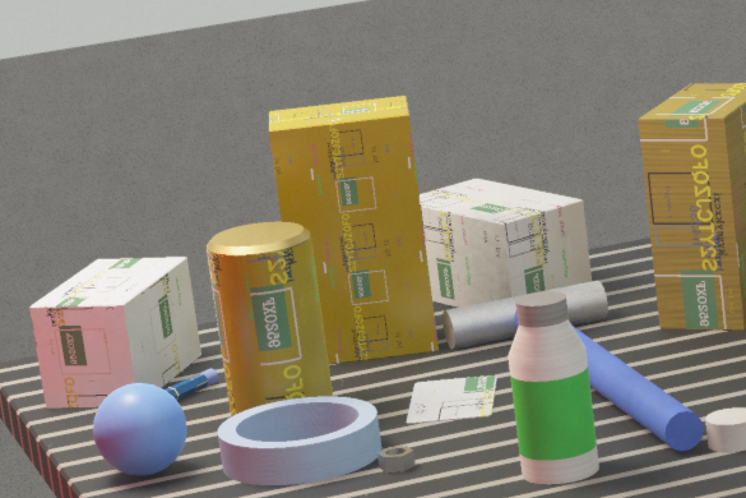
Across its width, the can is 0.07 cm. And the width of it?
Roughly 0.07 meters. The 0.07 cm figure must have the wrong number or unit.
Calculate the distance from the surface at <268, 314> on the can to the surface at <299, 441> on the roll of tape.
approx. 0.11 meters
